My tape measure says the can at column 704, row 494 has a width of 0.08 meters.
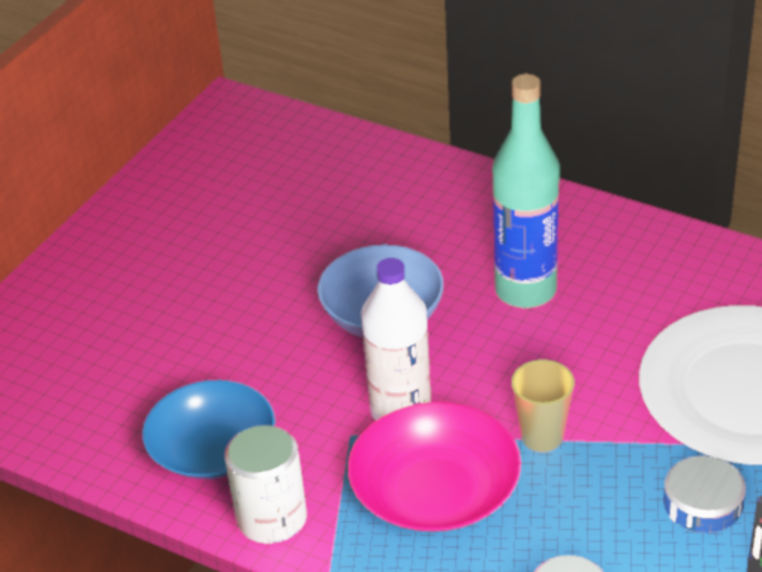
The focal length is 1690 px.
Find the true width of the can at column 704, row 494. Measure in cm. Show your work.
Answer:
Actual size ≈ 8.0 cm (your figure)
Answer: 8.0 cm
